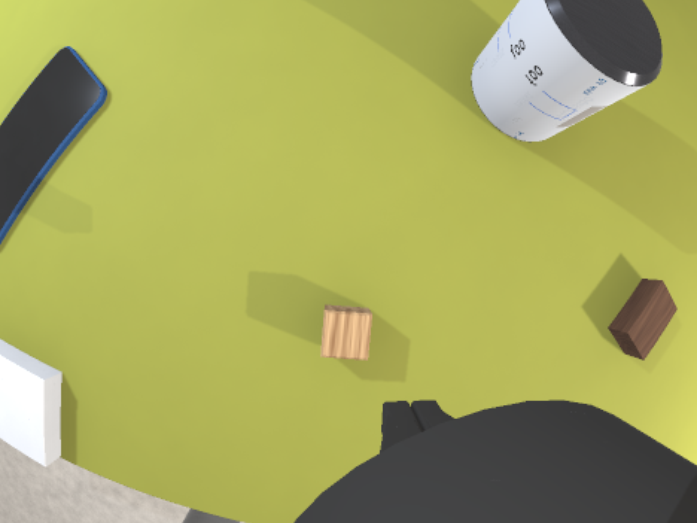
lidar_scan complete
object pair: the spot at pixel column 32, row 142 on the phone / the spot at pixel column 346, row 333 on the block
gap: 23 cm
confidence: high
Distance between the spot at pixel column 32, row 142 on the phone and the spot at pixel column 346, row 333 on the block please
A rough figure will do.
23 cm
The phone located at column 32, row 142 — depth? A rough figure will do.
18 cm
